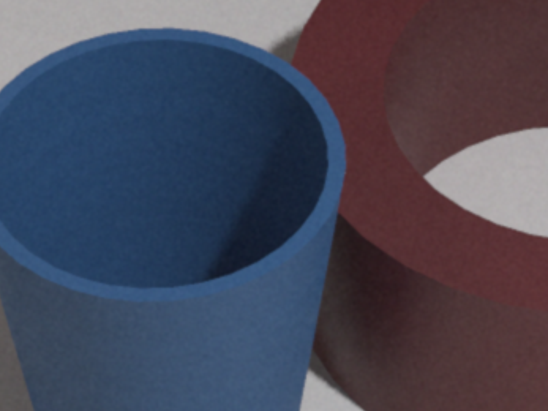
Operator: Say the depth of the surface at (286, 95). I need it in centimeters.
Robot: Roughly 67.6 cm.
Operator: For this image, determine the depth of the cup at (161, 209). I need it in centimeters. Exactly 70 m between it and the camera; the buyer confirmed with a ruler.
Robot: It looks closer to 70.5 cm, so I'd double-check that 70 m.
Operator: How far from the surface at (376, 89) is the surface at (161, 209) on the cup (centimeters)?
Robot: Estimated: 4.6 cm.
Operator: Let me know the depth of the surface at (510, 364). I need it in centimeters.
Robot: Maybe 68.6 cm.
